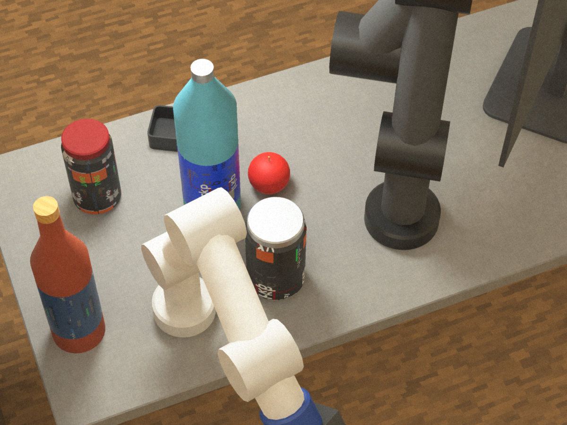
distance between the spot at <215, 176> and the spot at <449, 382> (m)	0.85
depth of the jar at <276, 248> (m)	1.62
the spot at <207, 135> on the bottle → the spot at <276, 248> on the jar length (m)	0.18
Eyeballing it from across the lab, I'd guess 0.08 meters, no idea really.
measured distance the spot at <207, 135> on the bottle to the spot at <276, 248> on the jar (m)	0.18
